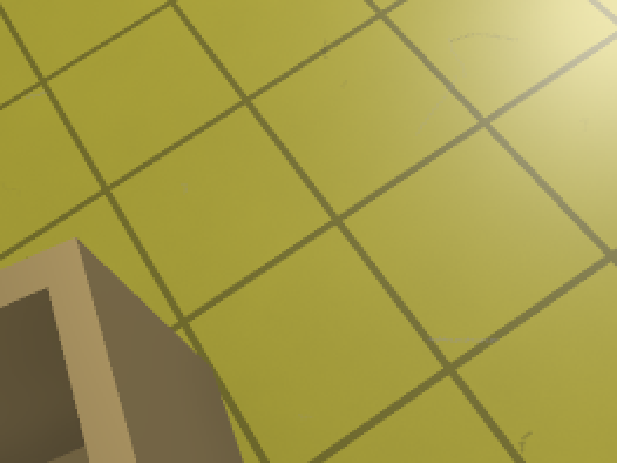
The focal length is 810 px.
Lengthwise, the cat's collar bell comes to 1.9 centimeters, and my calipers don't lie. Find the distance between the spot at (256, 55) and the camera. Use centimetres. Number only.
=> 24.4
